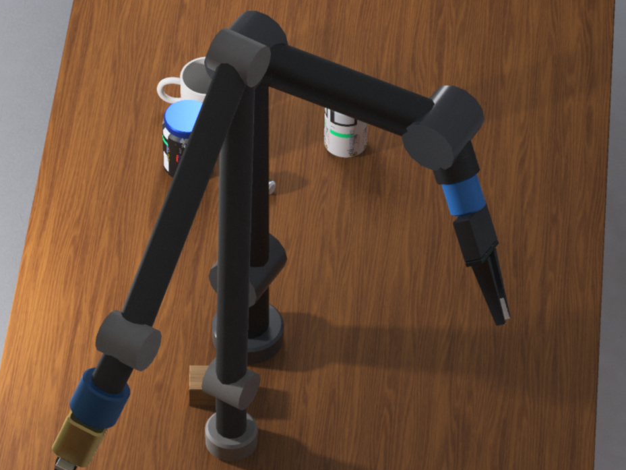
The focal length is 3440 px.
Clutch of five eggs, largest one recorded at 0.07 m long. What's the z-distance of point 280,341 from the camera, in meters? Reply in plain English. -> Around 5 m.
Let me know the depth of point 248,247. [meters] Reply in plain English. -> Maybe 4.6 m.
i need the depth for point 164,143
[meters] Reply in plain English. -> Somewhere near 5.21 m.
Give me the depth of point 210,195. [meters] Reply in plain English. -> 5.23 m.
